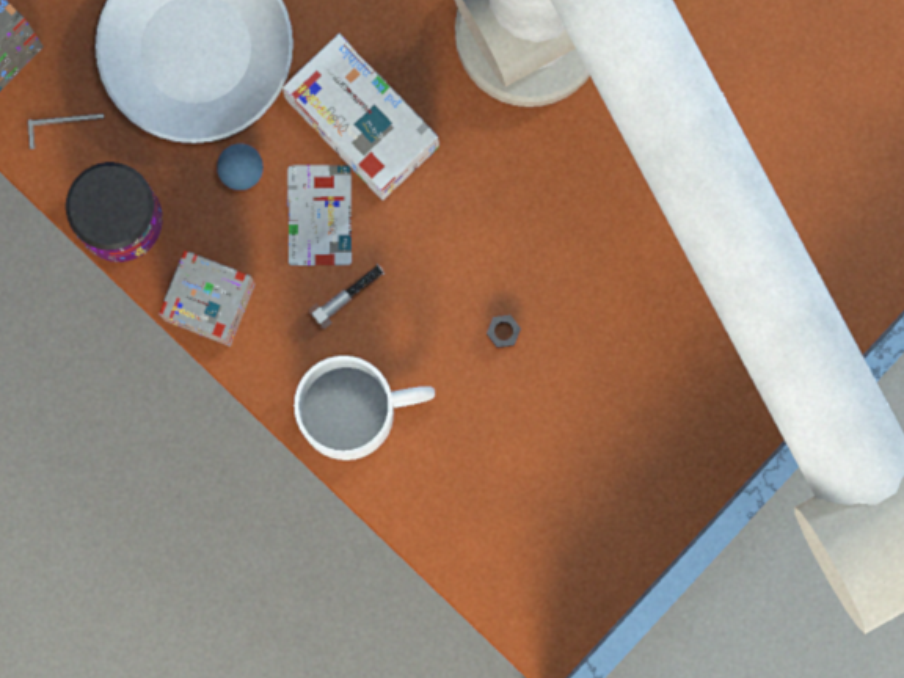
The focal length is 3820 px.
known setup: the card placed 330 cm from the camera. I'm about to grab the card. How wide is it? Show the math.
Depth ≈ 330.0 cm (as stated)
Edges: (289, 215), (350, 215)
Size in pixels = 350 - 289 = 61 px
Physical size = depth × size in pixels / focal length = 330.0 × 61 / 3820 = 5.3 cm
